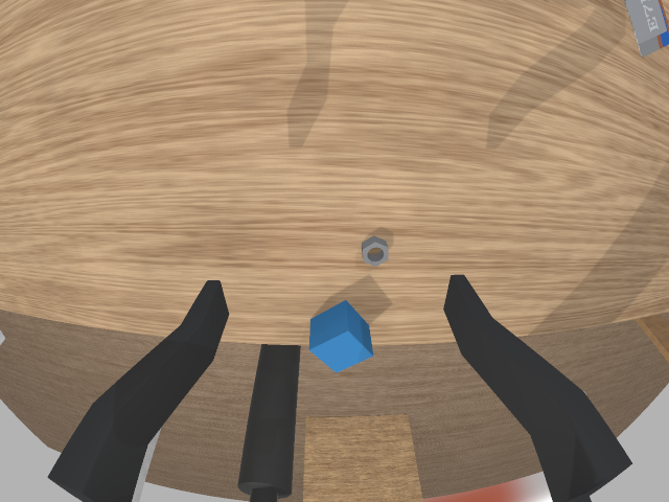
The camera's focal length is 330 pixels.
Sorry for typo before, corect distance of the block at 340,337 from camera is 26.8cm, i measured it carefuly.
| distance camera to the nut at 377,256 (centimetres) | 27.1 |
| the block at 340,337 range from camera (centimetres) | 26.8 |
